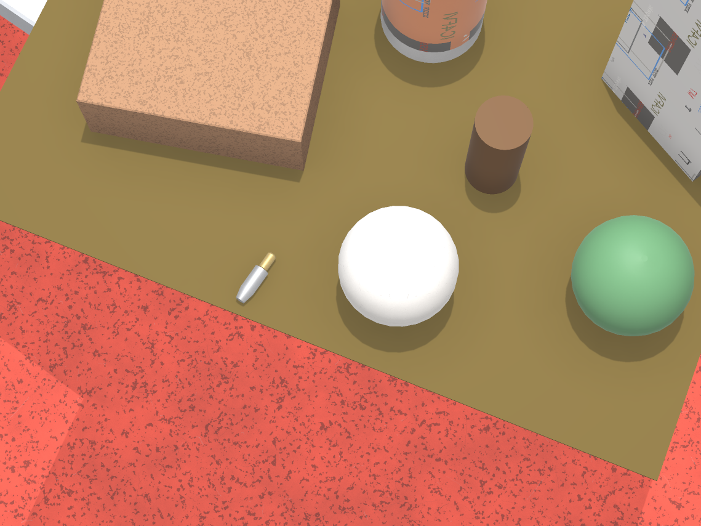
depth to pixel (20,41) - 1712 millimetres.
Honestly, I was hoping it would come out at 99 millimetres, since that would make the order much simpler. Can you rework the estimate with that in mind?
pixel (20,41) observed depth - 1712 millimetres.
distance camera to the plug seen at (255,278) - 788 millimetres.
